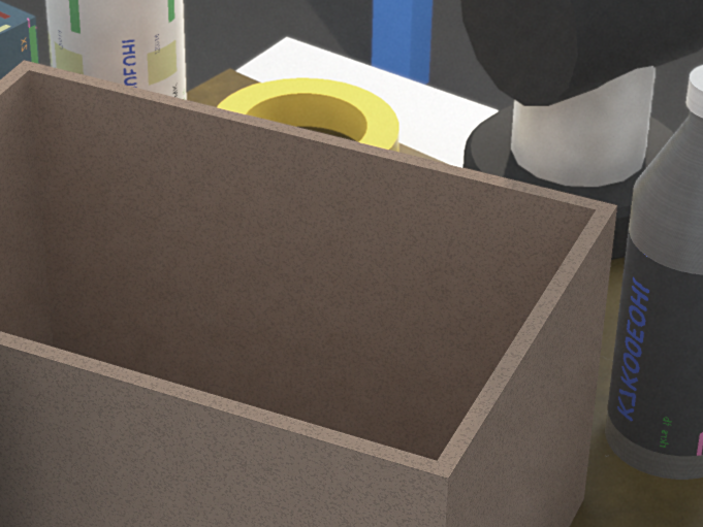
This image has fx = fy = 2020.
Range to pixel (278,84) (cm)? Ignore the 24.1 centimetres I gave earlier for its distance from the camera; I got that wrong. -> 125.6 centimetres.
